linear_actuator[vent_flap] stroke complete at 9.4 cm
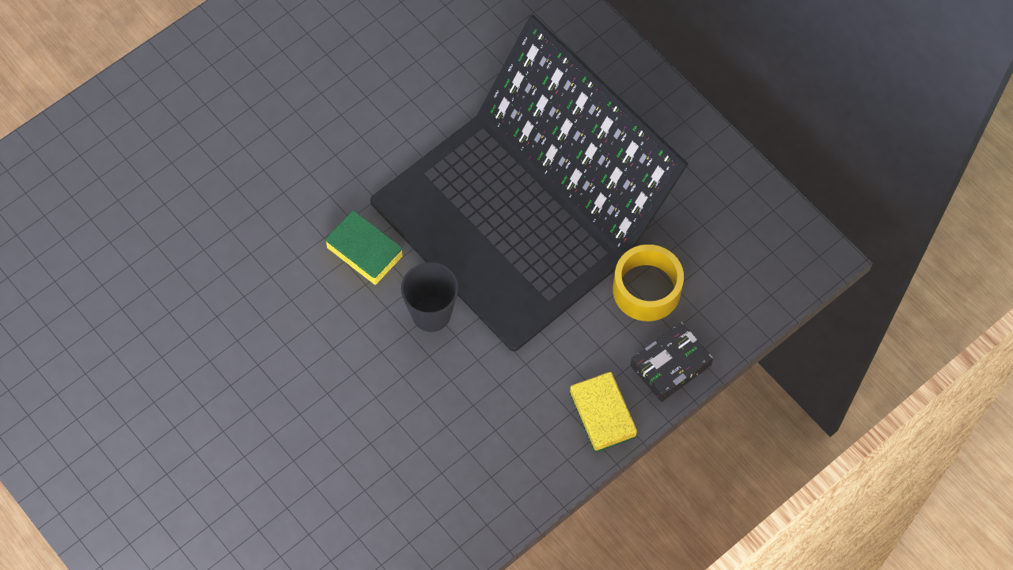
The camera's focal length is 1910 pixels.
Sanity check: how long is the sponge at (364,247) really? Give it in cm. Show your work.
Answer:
Distance ≈ 263.2 cm
Edge pixels: (337, 226), (390, 268)
Size in the image = √((390 − 337)² + (268 − 226)²) = 68 px
Real size = distance × size in the image / focal length = 263.2 × 68 / 1910 = 9.4 cm
